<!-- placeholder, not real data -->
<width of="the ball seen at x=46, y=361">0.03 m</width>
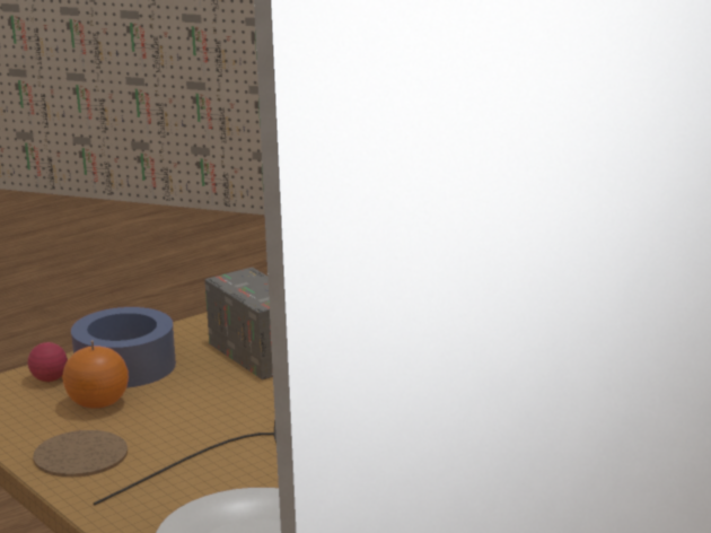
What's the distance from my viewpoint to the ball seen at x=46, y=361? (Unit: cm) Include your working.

Physical size: about 3.8 cm
Edges: (28, 356), (63, 366)
Apparent size = sqrt((63 - 28)^2 + (366 - 356)^2) = 36 px
Focal length: about 1650 px
Depth = focal length * physical size / apparent size = 1650 * 3.8 / 36 = 174.2 cm
